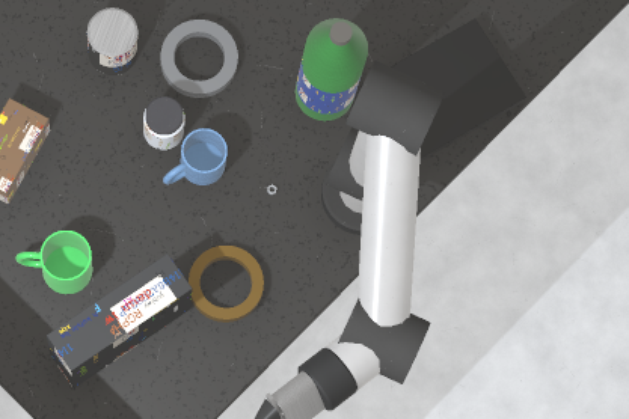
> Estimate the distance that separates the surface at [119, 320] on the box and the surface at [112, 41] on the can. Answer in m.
approx. 0.42 meters
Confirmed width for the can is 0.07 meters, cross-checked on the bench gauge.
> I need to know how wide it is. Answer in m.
0.07 meters
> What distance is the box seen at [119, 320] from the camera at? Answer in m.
approx. 3.51 meters
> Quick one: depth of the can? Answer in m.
approx. 3.67 meters
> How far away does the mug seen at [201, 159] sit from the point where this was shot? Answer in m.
approx. 3.73 meters
